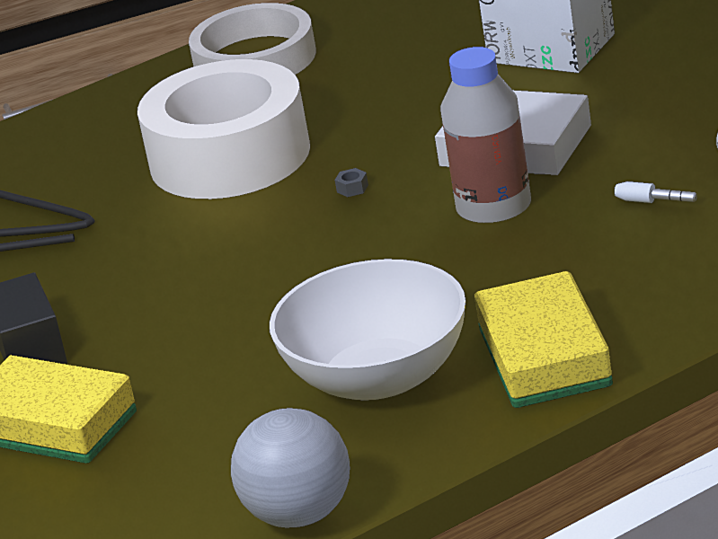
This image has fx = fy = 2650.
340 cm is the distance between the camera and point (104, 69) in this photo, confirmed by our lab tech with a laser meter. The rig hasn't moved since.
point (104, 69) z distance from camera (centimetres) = 340
